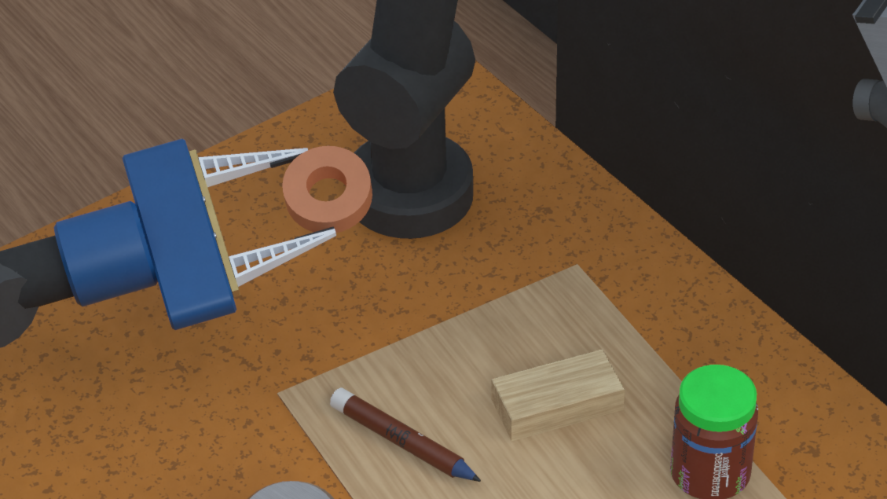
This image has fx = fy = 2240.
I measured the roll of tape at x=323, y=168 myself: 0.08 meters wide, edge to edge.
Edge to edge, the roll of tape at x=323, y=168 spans 0.08 meters.
